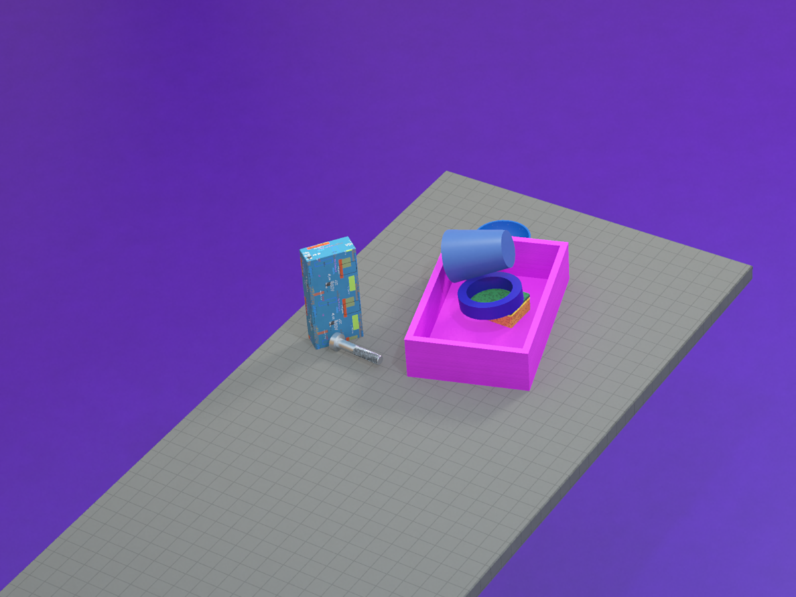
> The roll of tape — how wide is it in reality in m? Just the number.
0.1
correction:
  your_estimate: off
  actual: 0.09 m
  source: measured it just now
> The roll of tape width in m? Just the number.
0.09
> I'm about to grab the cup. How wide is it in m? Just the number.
0.06
